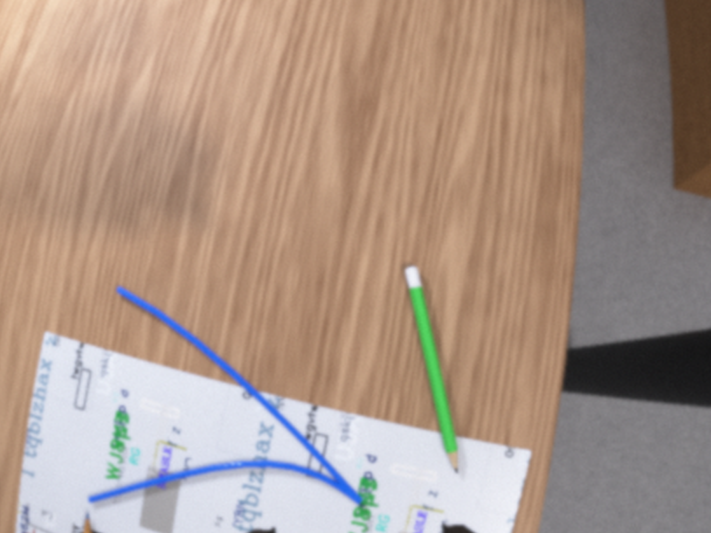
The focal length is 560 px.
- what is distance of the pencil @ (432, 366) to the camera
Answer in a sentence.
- I'd say 31.7 cm.
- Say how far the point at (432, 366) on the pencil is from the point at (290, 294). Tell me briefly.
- About 9.5 cm, straight-line.
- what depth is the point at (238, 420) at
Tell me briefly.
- 32.5 cm, roughly.
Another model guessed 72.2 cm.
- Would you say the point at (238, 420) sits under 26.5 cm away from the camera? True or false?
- False
